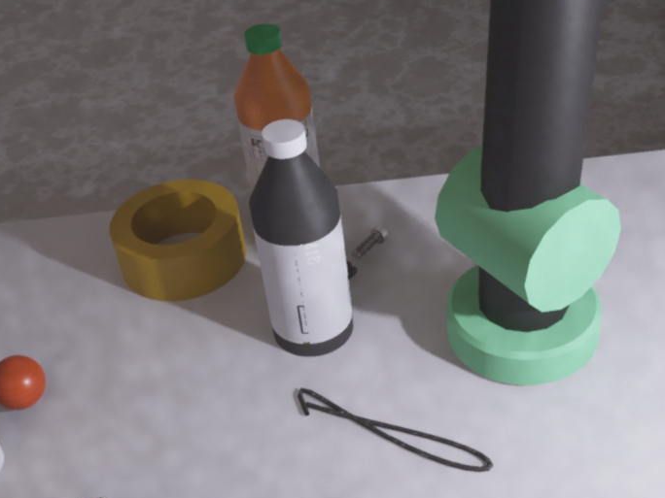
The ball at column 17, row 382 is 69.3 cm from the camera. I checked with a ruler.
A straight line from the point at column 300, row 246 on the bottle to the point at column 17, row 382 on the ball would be 22 cm long.
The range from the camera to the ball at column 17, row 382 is 69.3 cm.
